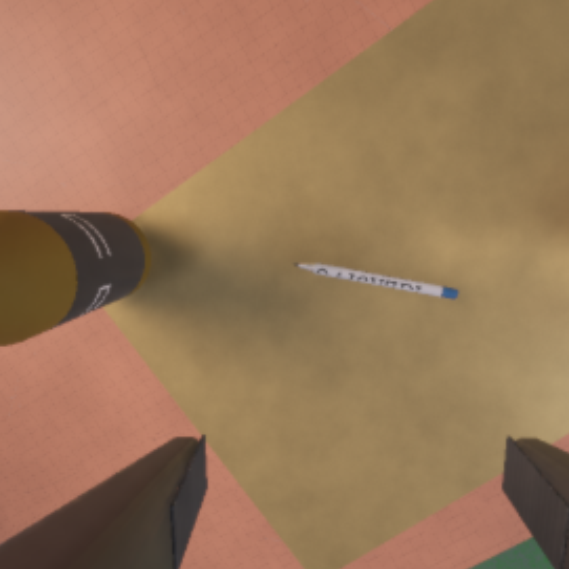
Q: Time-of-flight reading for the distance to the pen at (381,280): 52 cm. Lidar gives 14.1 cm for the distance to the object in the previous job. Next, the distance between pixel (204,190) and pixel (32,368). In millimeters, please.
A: 275 mm
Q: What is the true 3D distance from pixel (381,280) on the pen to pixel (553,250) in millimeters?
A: Straight line: 182 mm.
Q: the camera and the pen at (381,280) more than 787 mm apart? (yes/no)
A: no
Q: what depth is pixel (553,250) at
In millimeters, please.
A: The depth is 517 mm.
